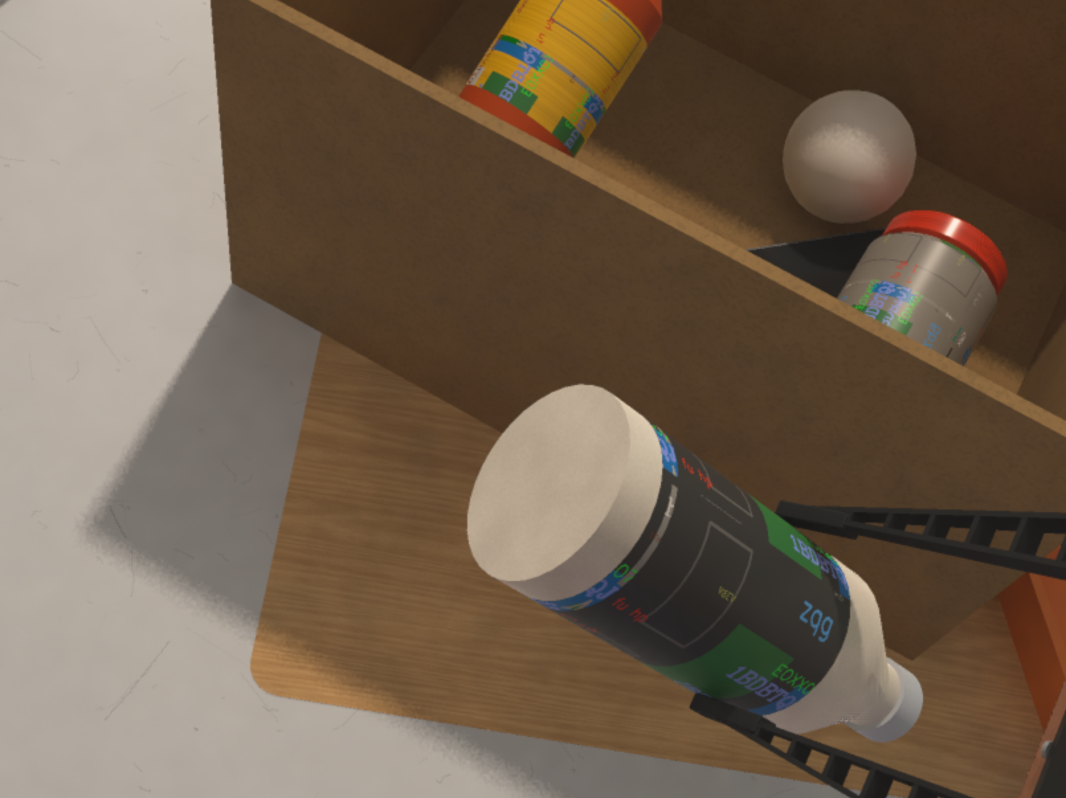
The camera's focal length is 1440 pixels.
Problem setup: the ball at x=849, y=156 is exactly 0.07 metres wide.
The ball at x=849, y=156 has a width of 0.07 metres.
